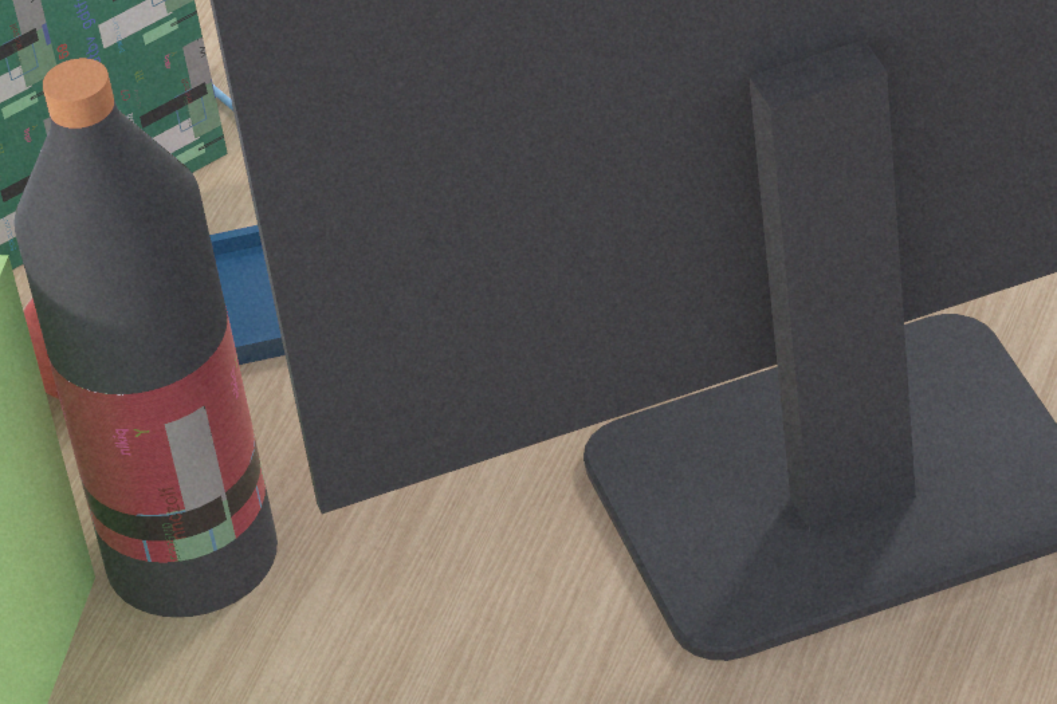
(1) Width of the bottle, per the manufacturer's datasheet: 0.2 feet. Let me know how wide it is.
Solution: 0.2 feet
